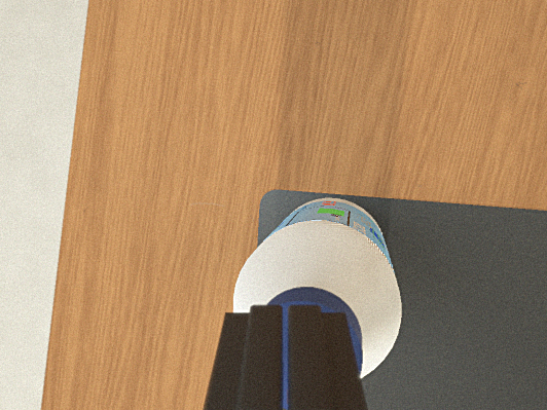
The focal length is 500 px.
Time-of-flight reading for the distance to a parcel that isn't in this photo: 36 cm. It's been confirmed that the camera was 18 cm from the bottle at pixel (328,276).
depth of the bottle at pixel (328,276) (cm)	18
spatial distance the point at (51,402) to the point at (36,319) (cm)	120.4
